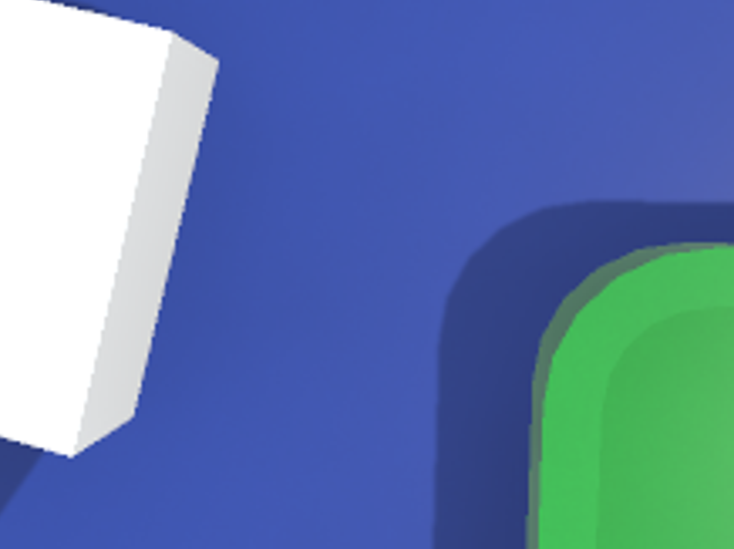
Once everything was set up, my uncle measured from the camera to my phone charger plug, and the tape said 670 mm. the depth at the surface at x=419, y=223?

171 mm

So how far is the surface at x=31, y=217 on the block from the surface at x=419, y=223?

52 mm

